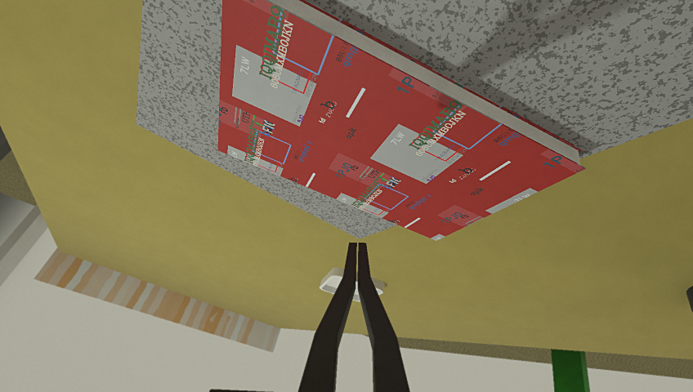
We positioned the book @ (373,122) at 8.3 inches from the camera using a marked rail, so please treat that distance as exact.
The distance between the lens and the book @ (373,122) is 8.3 inches.
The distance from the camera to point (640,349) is 20.6 inches.
